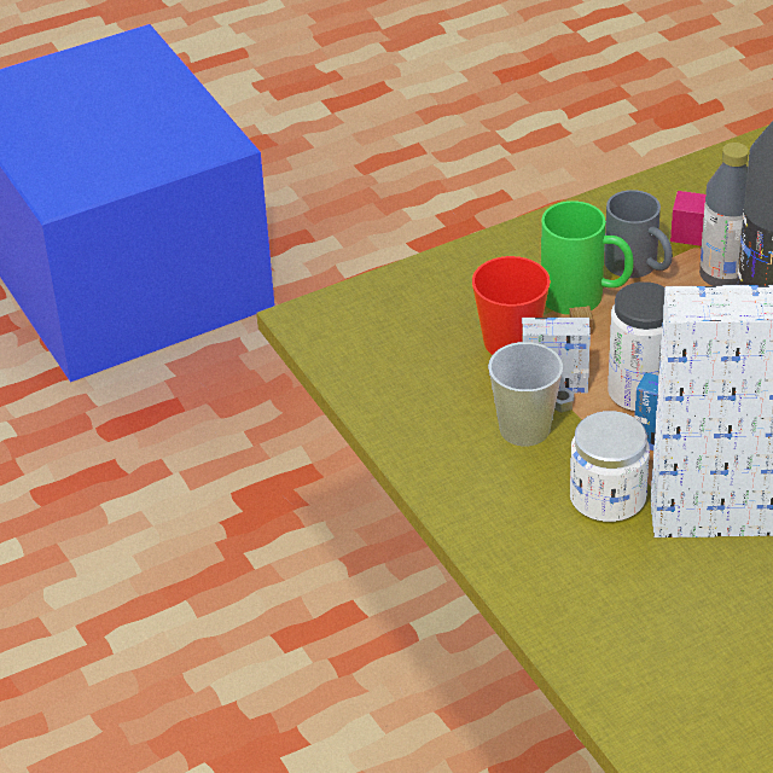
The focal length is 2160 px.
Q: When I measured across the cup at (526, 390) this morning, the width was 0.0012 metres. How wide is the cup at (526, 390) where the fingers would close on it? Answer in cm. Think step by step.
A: 0.0012 metres can't be right, so I'll go by the picture.
Depth ≈ 237.0 cm
Endpoints: (492, 387), (555, 400)
Span in pixels = √((555 − 492)² + (400 − 387)²) = 64 px
True span = depth × span in pixels / focal length = 237.0 × 64 / 2160 = 7.0 cm
